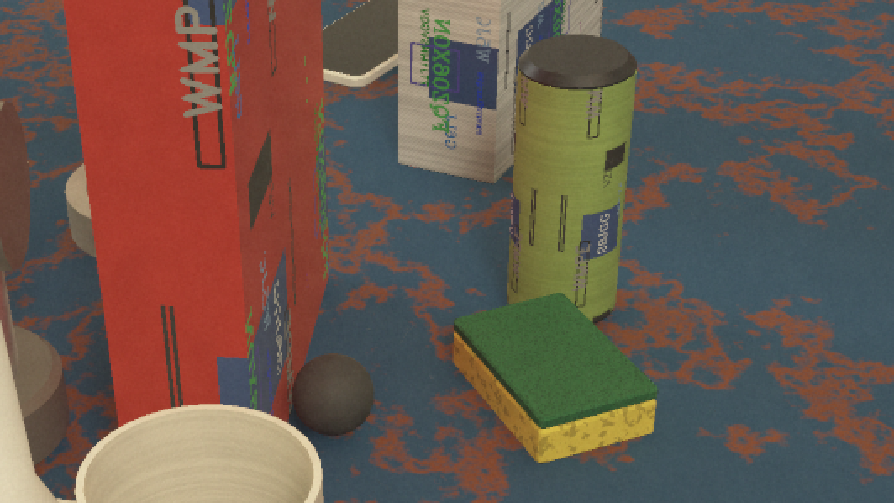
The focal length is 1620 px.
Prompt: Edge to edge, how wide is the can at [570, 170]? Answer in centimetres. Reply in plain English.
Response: Looks like 5.1 cm.

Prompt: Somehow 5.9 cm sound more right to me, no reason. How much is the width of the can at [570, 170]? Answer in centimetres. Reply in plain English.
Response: Just about 5.1 cm.

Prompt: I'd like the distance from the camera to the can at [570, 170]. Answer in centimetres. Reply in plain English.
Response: Depth: 73.8 cm.

